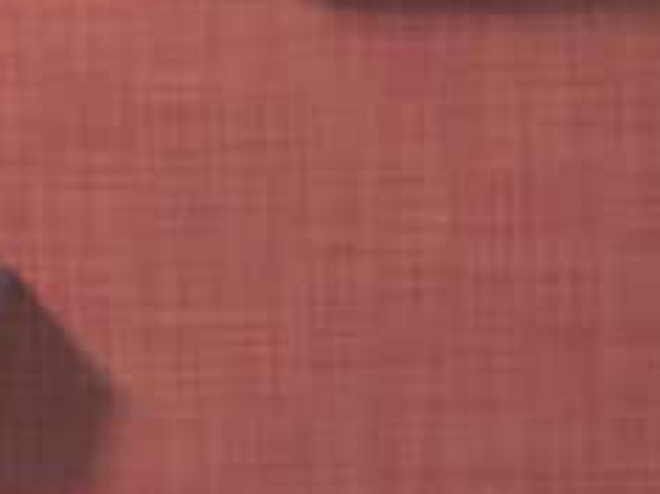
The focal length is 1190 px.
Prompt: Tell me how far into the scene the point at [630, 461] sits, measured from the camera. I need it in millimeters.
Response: It's 270 millimeters away.

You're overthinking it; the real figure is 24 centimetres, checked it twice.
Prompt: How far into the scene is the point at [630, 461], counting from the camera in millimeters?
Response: The answer is 240 millimeters.

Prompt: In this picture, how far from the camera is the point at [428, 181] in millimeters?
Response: Depth: 238 millimeters.

